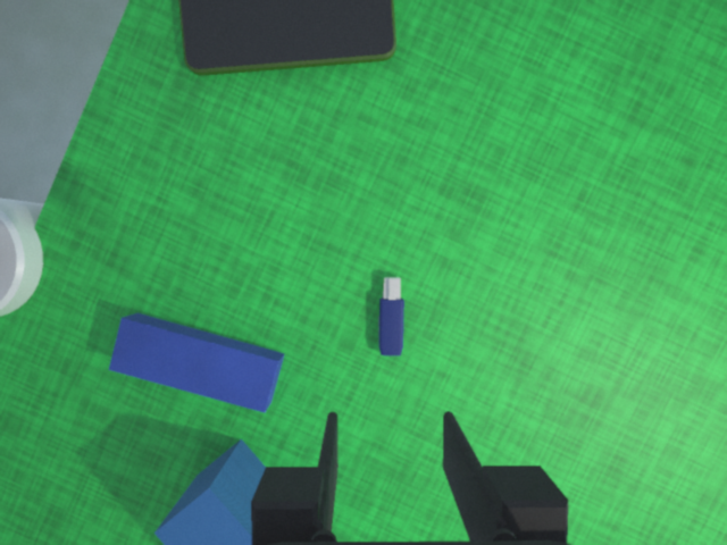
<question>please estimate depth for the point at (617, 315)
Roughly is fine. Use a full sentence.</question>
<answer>Relative to the camera, the point at (617, 315) sits at a depth of 31 cm.</answer>
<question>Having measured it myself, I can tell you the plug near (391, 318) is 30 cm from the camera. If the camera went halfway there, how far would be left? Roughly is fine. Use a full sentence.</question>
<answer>That would be 15 cm.</answer>
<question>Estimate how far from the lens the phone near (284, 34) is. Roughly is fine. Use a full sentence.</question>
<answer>The camera sees the phone near (284, 34) at a depth of 29 cm.</answer>
